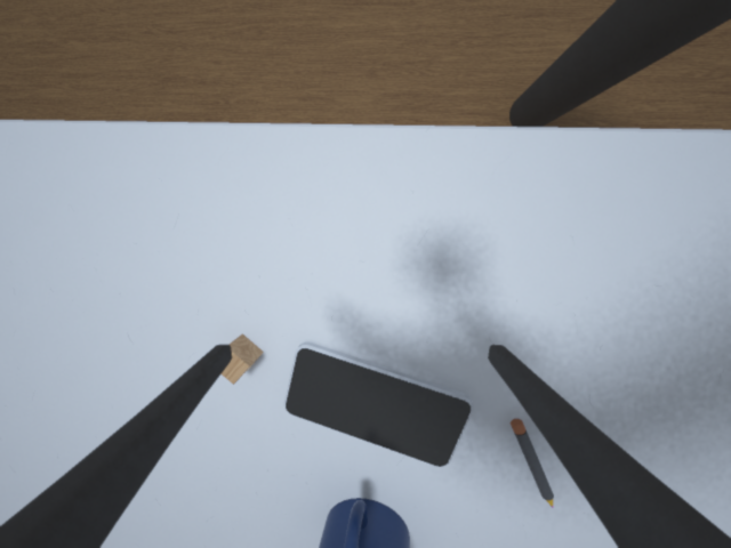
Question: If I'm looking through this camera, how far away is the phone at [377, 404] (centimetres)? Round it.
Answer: Its depth is about 24 cm.

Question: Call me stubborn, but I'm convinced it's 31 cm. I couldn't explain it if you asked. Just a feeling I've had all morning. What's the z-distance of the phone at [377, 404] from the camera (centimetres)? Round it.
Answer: That's 24 cm.

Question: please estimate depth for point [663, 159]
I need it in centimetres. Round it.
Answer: 17 cm, roughly.

